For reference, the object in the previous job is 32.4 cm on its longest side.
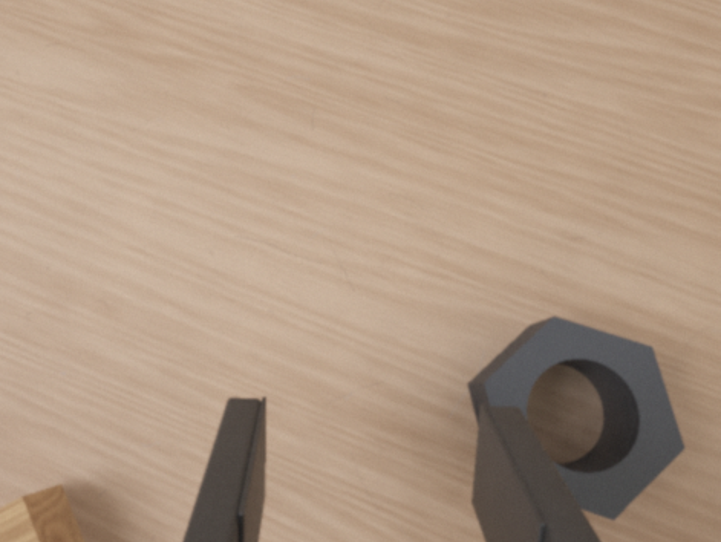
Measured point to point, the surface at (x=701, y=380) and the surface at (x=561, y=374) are 3.4 cm apart.
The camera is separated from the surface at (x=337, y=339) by 17.3 cm.
